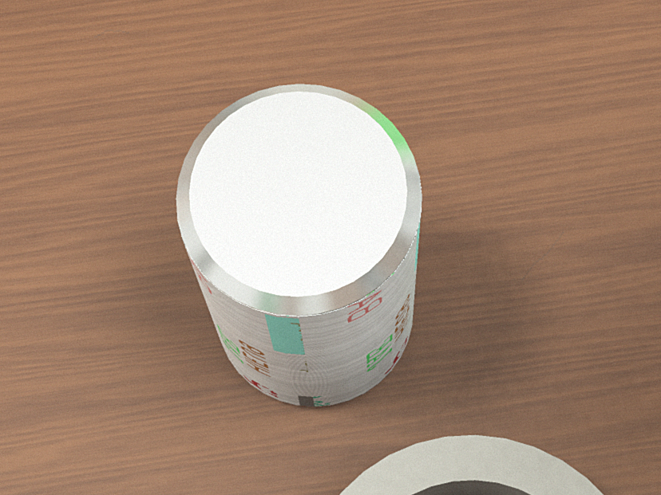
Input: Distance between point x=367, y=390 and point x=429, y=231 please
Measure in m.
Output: 0.061
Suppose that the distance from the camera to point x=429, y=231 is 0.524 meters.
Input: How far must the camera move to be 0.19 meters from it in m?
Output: 0.334
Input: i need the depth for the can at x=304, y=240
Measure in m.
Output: 0.401
